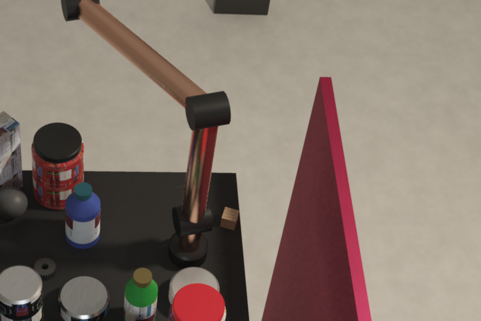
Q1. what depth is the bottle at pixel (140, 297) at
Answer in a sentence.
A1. The range from the camera to the bottle at pixel (140, 297) is 186 centimeters.

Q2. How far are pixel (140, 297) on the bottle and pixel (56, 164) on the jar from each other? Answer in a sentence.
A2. Measured point to point, pixel (140, 297) on the bottle and pixel (56, 164) on the jar are 29 centimeters apart.

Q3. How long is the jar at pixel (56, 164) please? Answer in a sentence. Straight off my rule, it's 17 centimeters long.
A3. The span of the jar at pixel (56, 164) along its longest direction is 17 centimeters.

